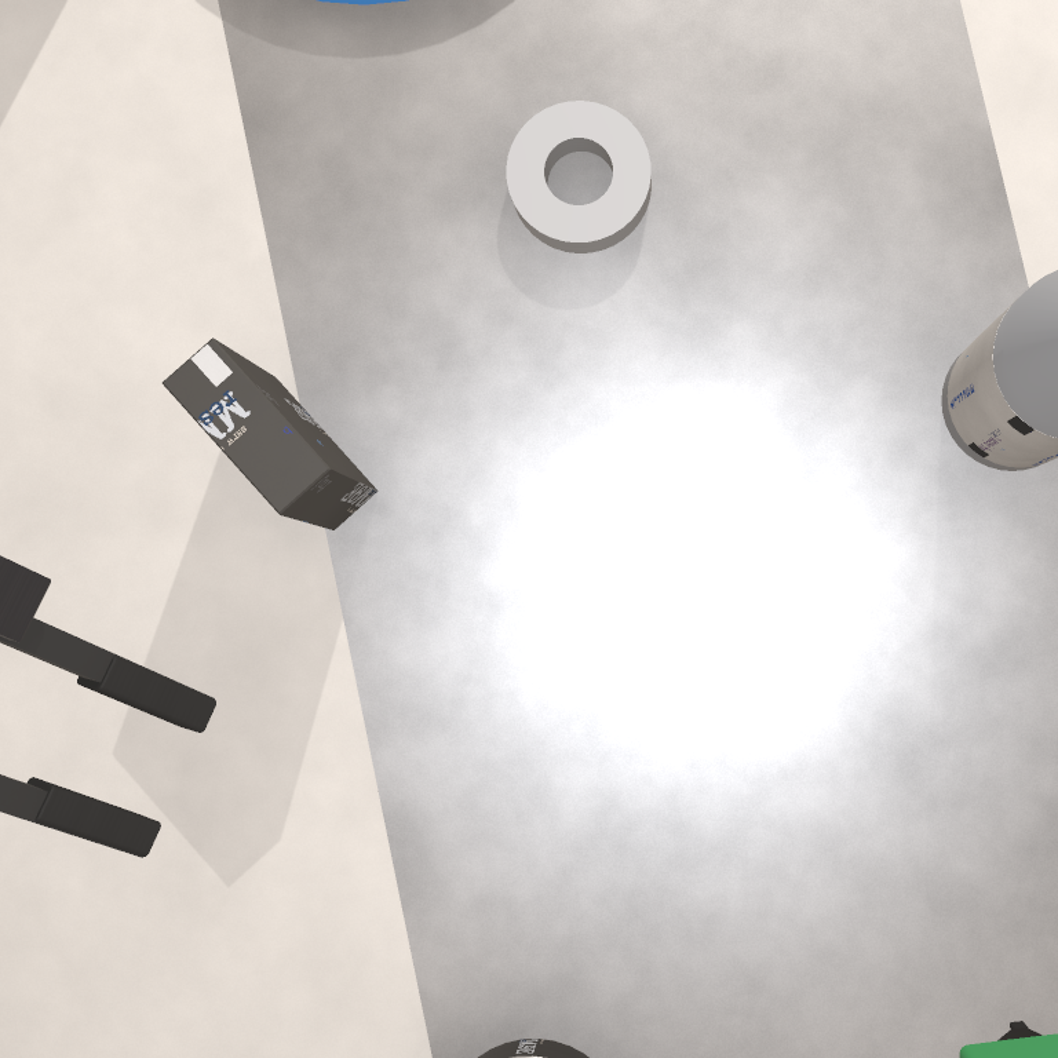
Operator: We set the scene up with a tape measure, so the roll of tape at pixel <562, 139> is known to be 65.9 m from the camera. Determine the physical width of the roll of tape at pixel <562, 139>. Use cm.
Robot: 6.6 centimeters
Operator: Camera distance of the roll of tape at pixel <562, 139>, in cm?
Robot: That 65.9 m doesn't fit this picture. I'd estimate 65.9 centimeters.
